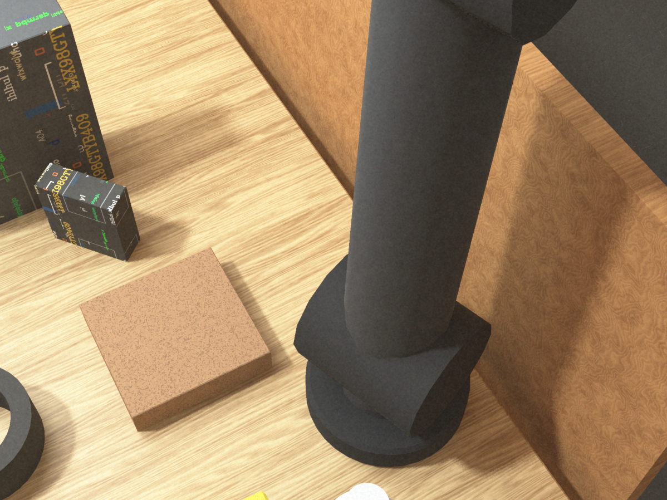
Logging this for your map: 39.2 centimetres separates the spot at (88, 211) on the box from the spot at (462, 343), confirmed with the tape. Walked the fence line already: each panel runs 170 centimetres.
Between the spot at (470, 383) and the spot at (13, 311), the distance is 45 centimetres.
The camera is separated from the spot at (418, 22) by 52.3 centimetres.
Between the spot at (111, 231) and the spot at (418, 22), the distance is 53.9 centimetres.
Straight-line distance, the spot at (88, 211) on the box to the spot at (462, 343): 39.2 centimetres.
